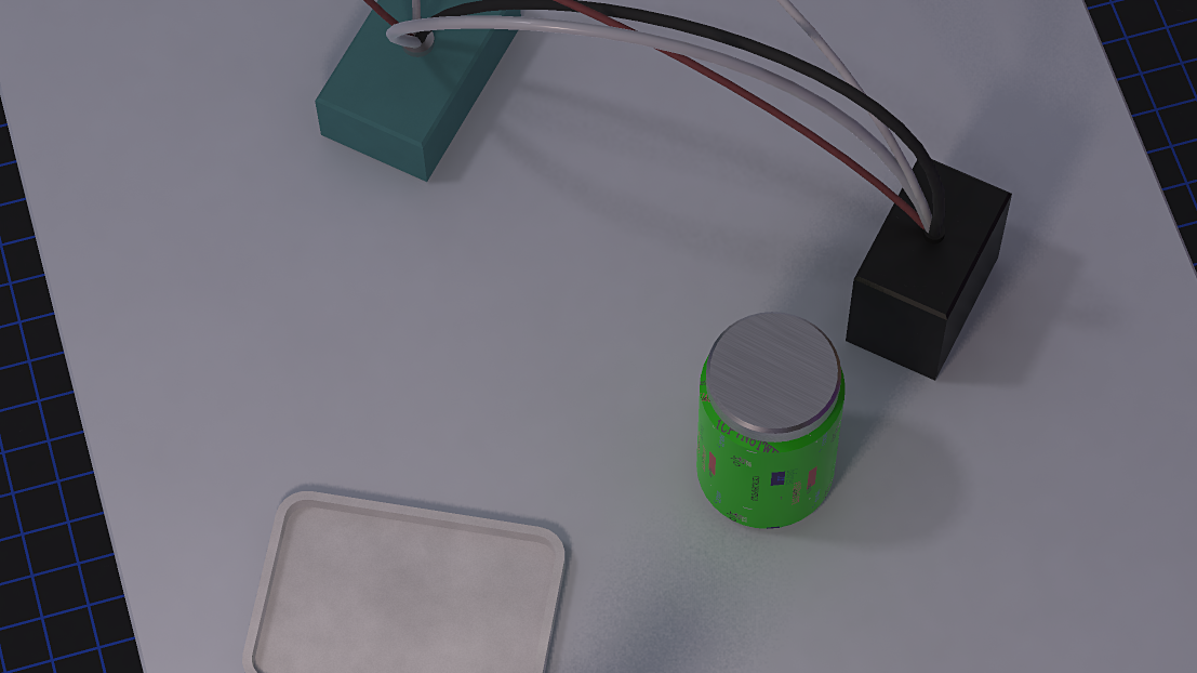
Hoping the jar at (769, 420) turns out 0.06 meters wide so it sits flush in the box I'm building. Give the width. Around 0.08 meters
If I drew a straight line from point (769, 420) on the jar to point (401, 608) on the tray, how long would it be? Around 0.25 meters
